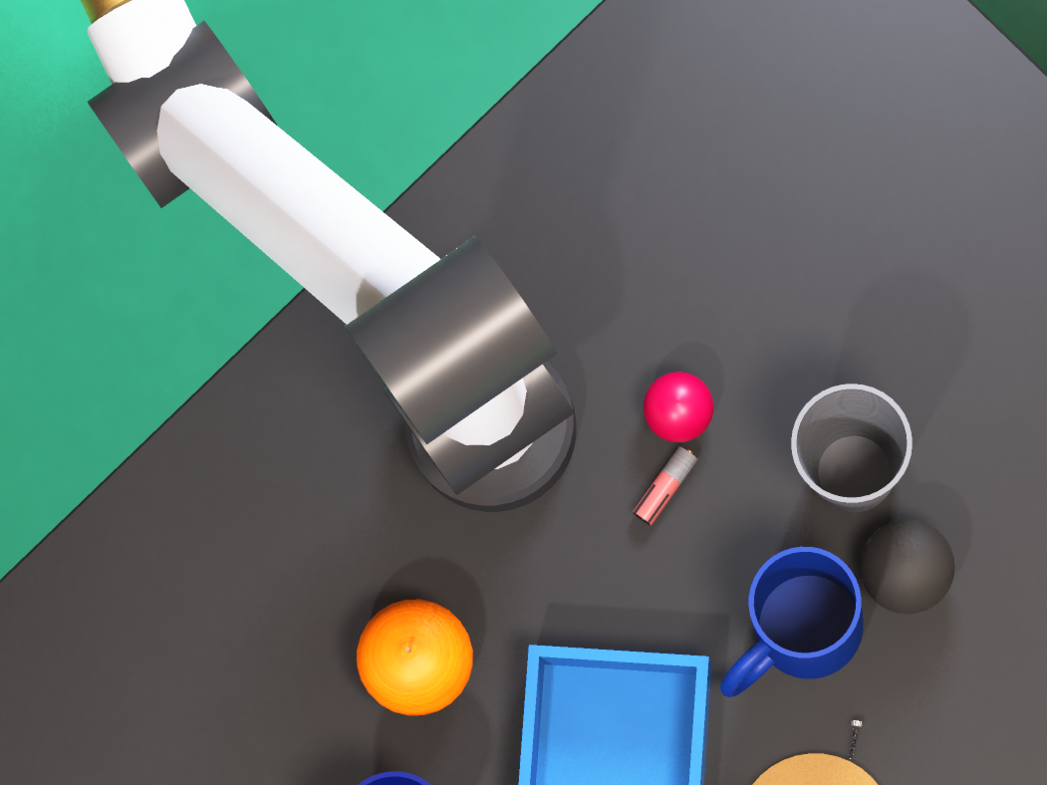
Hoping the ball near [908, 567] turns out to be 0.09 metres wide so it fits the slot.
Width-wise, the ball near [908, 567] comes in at 0.06 metres.
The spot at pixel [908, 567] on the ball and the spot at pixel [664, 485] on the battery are 0.16 metres apart.
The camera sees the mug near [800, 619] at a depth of 2.96 metres.
